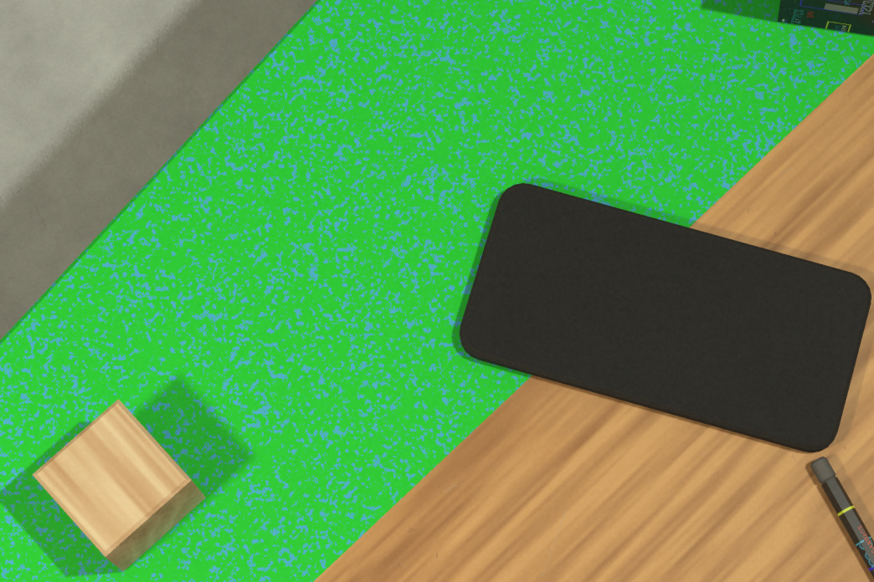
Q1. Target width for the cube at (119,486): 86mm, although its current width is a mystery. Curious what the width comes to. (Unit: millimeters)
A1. 42mm

